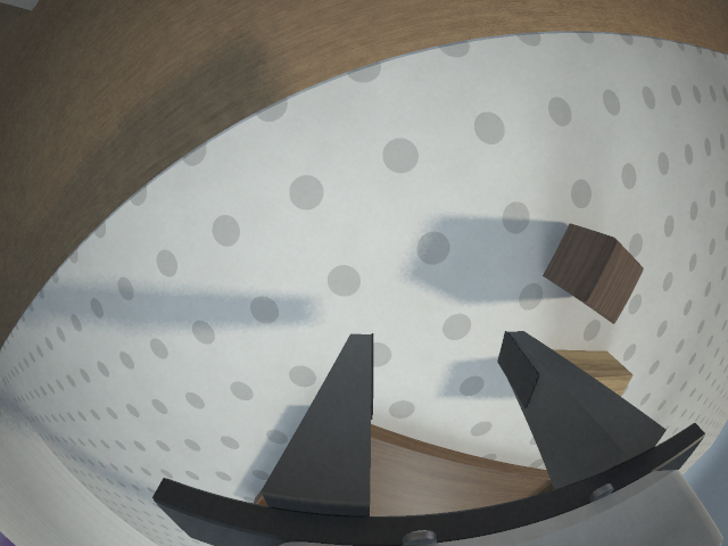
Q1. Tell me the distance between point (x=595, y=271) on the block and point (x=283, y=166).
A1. 5.4 inches

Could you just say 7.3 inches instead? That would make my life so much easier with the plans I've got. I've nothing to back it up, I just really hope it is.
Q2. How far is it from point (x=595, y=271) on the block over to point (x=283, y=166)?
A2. 5.4 inches

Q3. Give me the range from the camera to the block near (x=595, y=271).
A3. 3.7 inches

